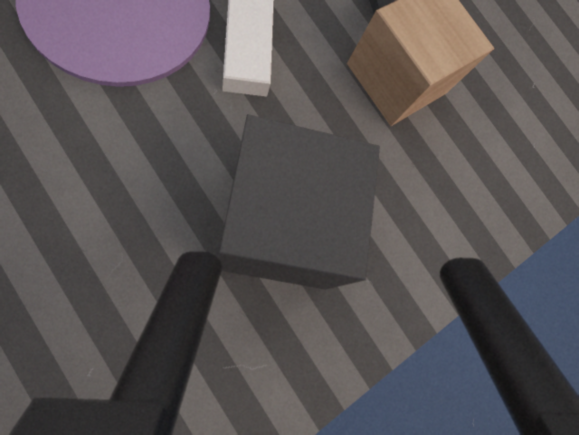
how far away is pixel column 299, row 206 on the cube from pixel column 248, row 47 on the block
10.4cm
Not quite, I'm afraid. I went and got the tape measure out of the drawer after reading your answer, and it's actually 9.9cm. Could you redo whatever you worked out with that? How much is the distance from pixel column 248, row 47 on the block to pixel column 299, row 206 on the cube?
9.9cm
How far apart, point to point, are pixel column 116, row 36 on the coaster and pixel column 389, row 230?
16.5cm
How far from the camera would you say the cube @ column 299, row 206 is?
14.7cm
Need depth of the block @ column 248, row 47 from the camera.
20.2cm
